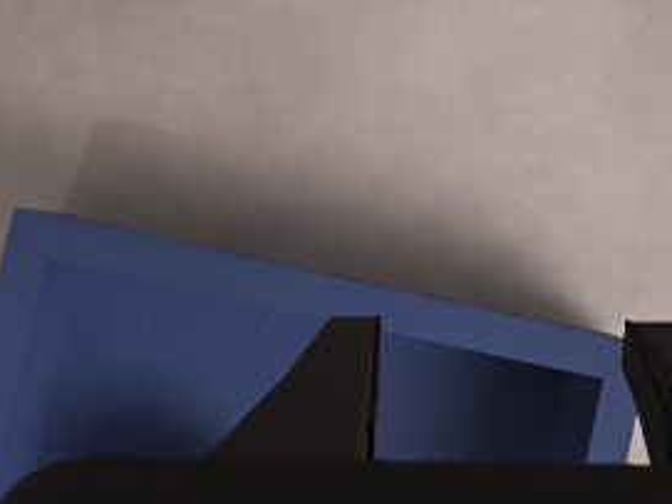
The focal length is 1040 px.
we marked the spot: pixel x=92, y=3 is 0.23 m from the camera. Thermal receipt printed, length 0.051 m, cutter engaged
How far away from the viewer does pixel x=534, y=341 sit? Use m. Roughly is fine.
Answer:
0.2 m.
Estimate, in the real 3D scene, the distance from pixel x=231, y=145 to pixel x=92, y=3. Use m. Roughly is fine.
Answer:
0.04 m.
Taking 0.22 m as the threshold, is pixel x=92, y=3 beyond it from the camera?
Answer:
Yep.
